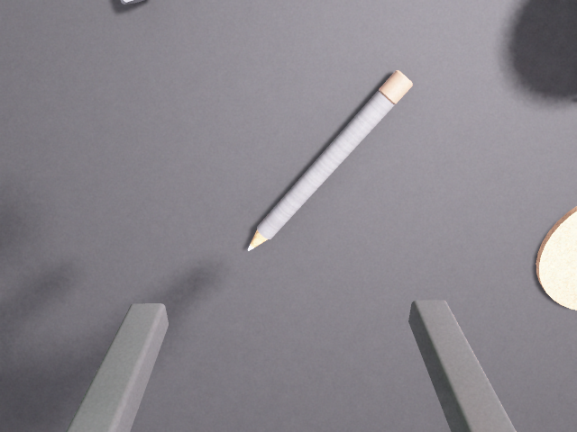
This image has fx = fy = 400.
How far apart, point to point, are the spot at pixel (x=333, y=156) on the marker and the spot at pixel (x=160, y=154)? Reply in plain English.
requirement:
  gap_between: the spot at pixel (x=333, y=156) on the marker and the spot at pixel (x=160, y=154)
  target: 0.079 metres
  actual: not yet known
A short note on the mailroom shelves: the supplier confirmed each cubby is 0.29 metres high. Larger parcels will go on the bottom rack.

Straight-line distance, the spot at pixel (x=333, y=156) on the marker to the spot at pixel (x=160, y=154): 0.108 metres.

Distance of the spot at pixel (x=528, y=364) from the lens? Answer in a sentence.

The depth at the spot at pixel (x=528, y=364) is 0.321 metres.

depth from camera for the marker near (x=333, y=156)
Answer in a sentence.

The marker near (x=333, y=156) is at a depth of 0.237 metres.

